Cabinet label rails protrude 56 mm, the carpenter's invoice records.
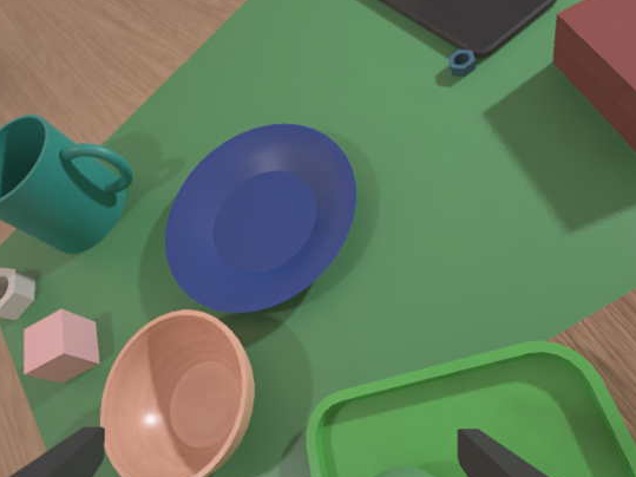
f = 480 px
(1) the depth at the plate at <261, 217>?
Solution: 342 mm
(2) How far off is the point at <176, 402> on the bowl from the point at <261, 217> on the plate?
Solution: 135 mm
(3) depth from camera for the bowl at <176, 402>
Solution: 303 mm
